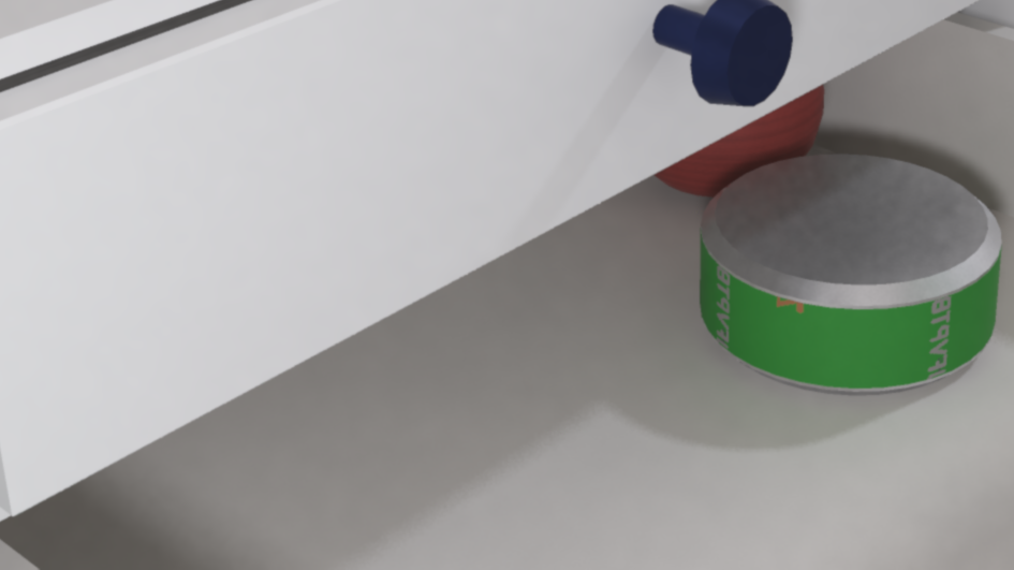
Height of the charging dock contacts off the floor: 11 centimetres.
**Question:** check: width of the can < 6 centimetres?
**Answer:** no

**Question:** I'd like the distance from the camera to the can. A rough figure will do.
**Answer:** 52 centimetres

